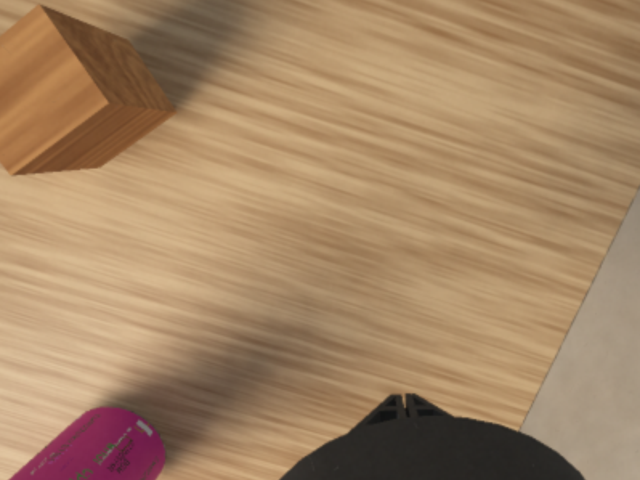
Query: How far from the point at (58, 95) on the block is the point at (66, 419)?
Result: 7.1 inches.
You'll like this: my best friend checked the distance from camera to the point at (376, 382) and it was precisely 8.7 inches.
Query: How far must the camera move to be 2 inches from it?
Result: 6.7 inches.
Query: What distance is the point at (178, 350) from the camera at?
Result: 9.2 inches.
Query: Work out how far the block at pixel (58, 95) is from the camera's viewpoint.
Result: 6.3 inches.
